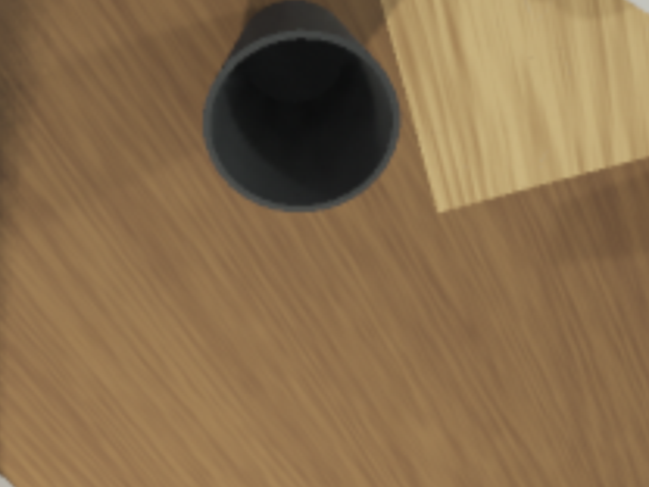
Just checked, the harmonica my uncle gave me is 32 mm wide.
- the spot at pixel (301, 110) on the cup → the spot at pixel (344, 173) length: 66 mm
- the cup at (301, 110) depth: 429 mm
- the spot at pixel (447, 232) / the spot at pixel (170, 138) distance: 153 mm
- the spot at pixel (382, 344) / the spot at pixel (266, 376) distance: 69 mm
